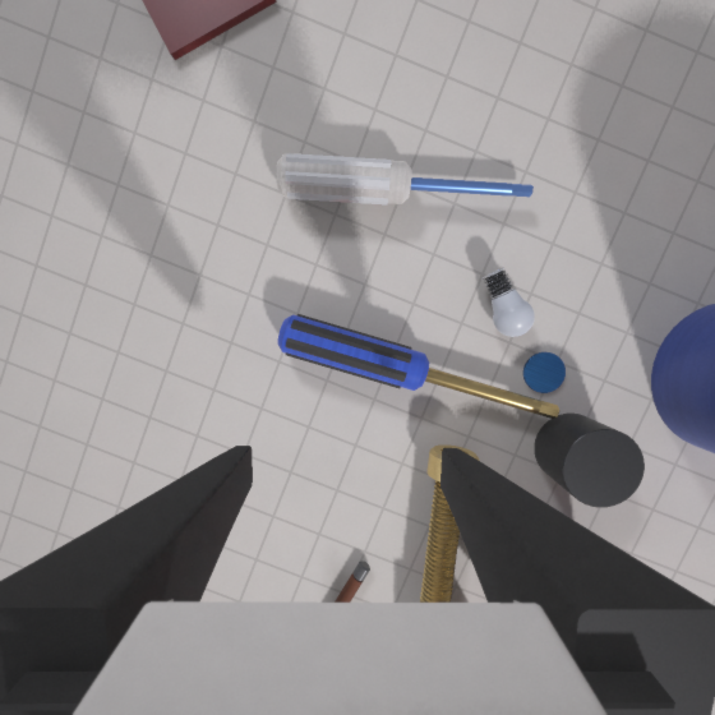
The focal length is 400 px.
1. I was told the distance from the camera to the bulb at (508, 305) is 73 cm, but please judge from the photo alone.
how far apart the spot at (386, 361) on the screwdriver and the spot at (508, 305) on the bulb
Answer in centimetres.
6.4
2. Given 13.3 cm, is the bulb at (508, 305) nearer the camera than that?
no
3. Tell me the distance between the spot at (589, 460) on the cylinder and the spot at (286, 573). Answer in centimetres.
16.8
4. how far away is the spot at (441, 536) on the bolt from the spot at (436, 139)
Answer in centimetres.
19.8
